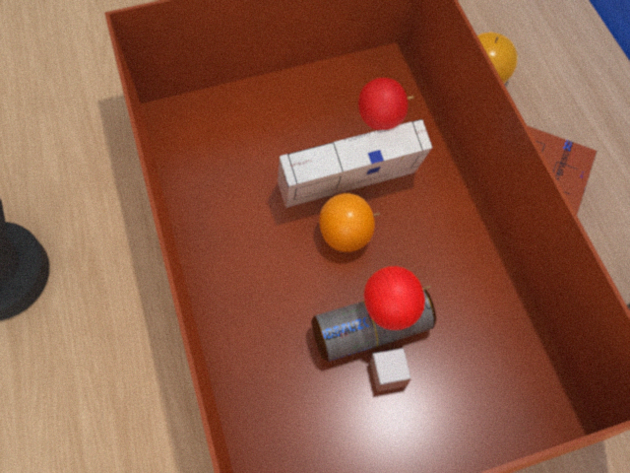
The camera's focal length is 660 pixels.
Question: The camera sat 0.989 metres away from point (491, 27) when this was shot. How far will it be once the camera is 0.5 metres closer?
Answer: 0.489 metres

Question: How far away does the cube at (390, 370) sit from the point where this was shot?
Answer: 0.72 metres

